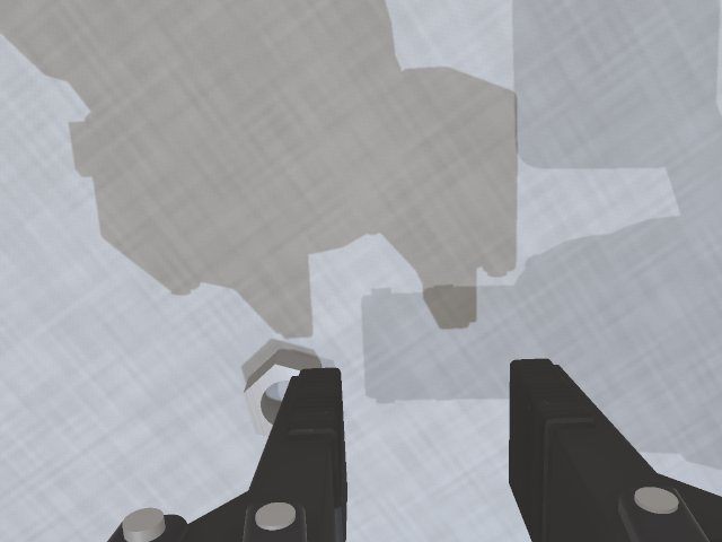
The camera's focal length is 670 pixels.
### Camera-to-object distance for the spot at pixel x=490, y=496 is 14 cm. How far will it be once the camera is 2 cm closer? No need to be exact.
12 cm.

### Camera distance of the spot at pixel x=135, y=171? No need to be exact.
Roughly 12 cm.

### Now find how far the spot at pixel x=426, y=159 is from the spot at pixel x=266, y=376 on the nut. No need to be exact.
Roughly 5 cm.

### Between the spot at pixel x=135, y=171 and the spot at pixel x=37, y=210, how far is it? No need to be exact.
Roughly 2 cm.

